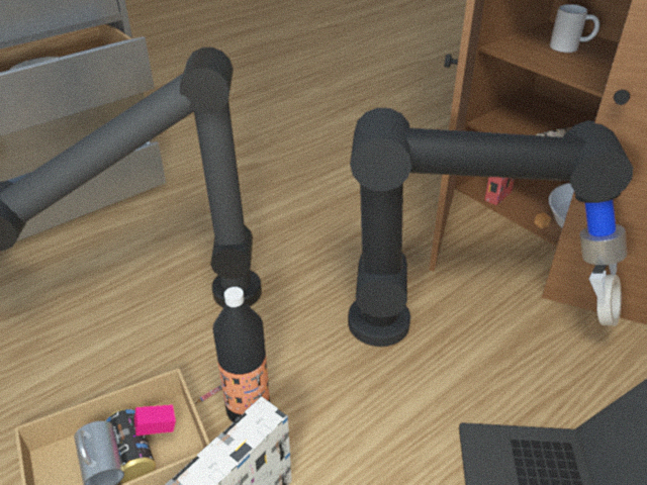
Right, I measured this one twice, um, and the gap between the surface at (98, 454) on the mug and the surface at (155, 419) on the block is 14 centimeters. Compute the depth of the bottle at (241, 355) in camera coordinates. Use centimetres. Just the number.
129.6

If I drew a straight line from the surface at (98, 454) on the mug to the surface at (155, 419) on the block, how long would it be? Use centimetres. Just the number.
14

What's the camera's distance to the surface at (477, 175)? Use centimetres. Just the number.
138

